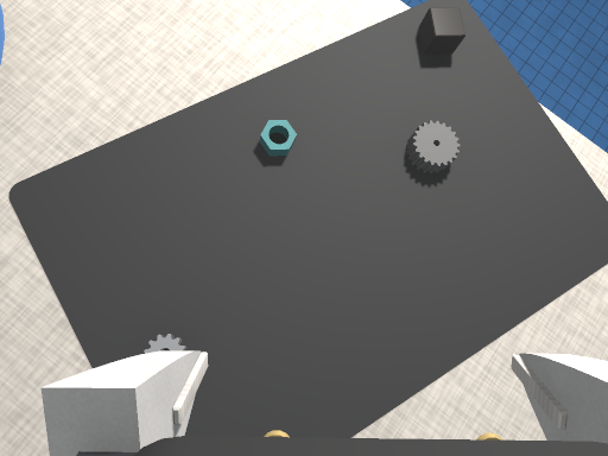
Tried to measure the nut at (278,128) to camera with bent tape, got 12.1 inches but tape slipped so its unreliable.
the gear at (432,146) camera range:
16.5 inches
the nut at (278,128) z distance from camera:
16.3 inches
